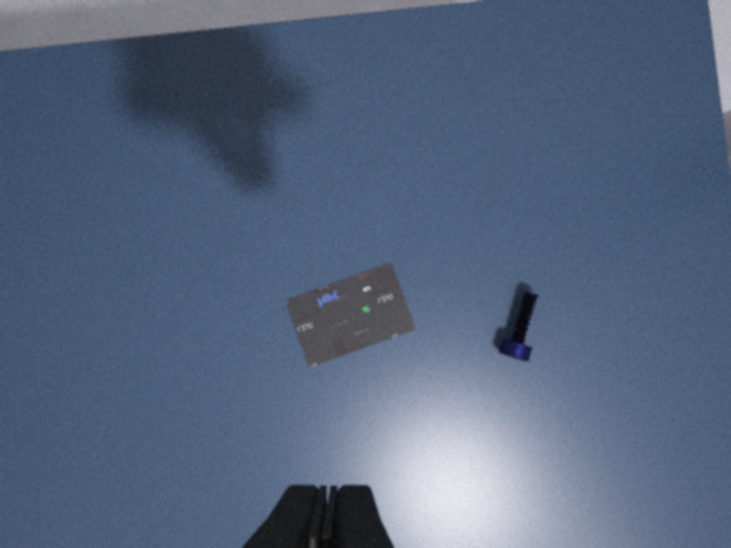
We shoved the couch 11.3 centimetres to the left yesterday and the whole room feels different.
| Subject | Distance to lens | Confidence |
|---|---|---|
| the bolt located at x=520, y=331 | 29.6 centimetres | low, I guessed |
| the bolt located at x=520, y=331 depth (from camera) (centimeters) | 41.5 |
